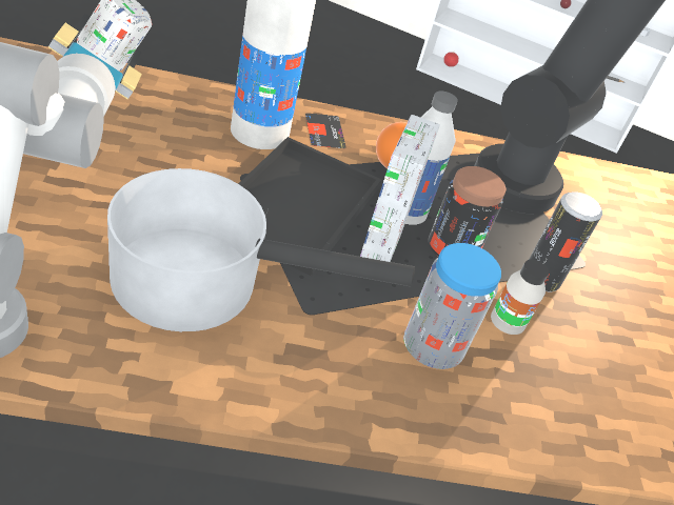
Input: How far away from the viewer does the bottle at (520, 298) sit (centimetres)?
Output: about 88.8 centimetres
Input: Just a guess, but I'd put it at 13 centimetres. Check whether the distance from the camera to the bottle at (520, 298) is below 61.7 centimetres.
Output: no
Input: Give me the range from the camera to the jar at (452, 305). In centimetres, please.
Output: about 78.8 centimetres
